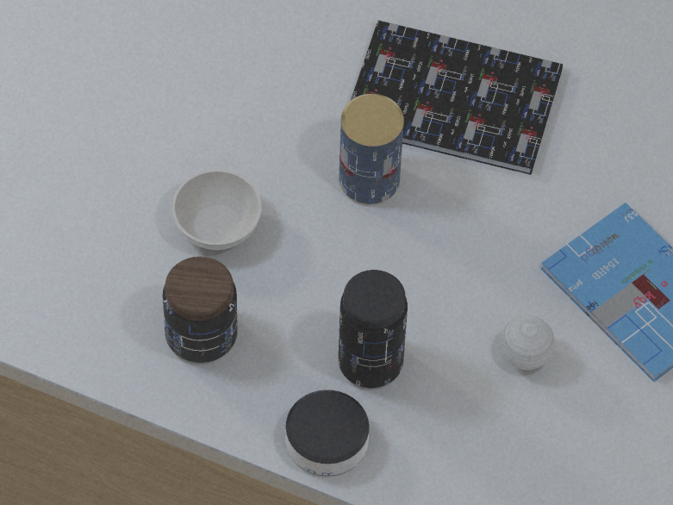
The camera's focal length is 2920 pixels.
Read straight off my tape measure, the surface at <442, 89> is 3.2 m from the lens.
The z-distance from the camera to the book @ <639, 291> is 3.07 m.
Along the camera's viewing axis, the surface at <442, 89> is 3.2 m out.
